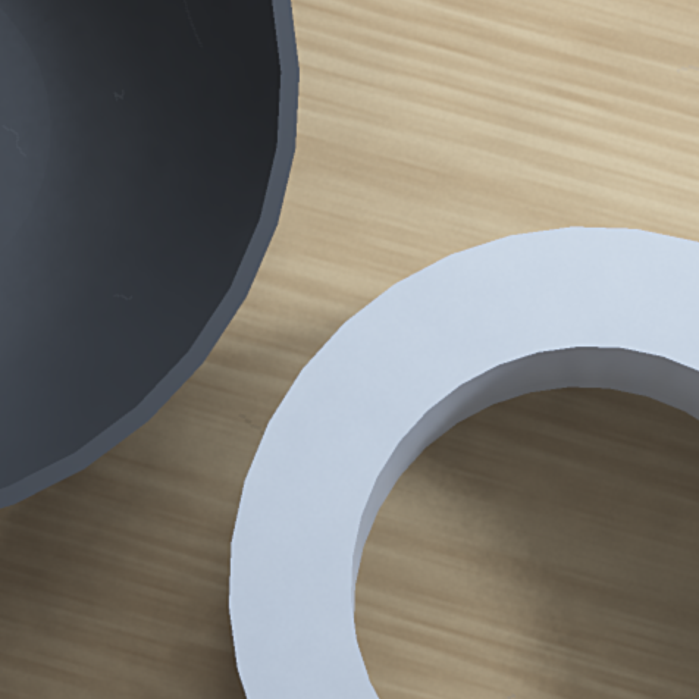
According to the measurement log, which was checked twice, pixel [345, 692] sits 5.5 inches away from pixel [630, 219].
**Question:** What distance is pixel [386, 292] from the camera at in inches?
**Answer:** 39.4 inches.

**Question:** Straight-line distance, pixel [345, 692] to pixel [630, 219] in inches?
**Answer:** 5.5 inches.

